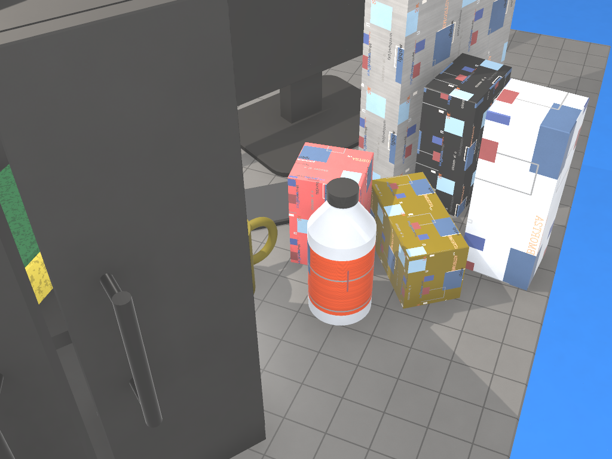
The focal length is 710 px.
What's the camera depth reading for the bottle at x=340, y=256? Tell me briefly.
I'd estimate 666 millimeters.

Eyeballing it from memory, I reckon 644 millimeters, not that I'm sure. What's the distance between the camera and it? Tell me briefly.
I'd say 666 millimeters.

